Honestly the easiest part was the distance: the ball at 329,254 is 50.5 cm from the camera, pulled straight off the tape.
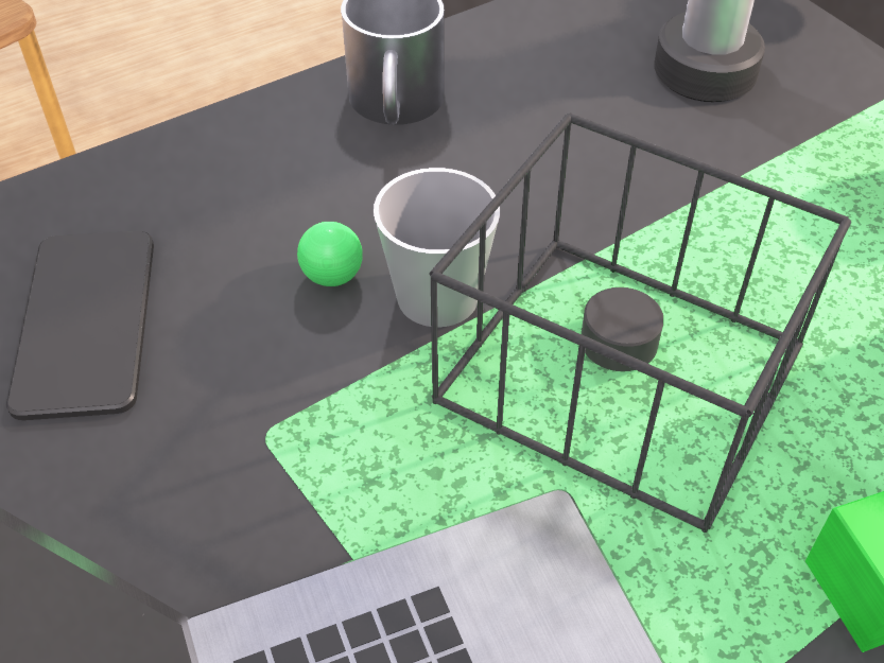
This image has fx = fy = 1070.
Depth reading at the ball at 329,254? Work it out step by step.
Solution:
Distance: about 50.5 cm (your figure)
Answer: 50.5 cm
